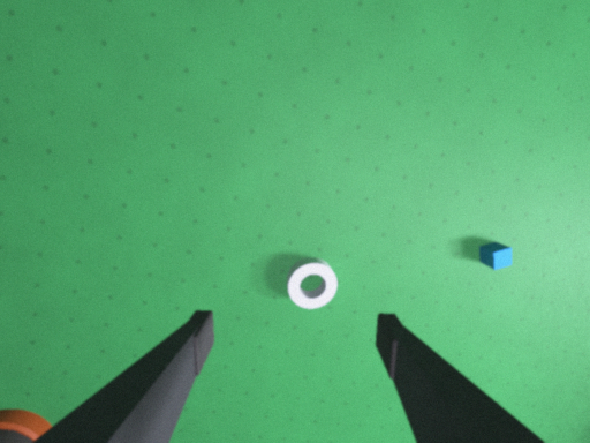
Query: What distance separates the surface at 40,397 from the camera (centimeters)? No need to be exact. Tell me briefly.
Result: Somewhere near 33 cm.
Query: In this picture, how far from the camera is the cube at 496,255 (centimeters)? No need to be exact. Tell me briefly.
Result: Depth: 34 cm.
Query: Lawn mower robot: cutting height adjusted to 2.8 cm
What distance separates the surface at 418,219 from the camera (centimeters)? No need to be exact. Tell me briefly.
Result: Looks like 34 cm.
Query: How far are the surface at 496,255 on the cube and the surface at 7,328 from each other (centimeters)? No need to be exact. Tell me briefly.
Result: Somewhere around 57 cm.
